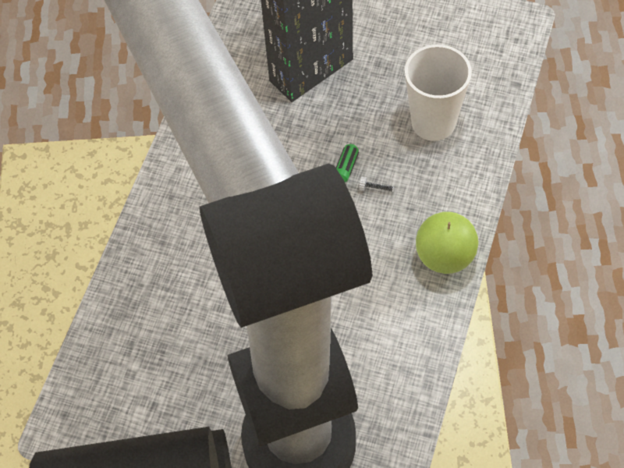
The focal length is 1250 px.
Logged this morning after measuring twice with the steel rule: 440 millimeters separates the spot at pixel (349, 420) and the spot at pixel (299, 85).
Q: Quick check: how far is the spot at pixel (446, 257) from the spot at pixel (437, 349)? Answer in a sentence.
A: The vector from the spot at pixel (446, 257) to the spot at pixel (437, 349) has a length of 100 millimeters.
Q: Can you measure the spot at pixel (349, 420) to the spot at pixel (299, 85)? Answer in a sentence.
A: The direct distance between the spot at pixel (349, 420) and the spot at pixel (299, 85) works out to 440 millimeters.
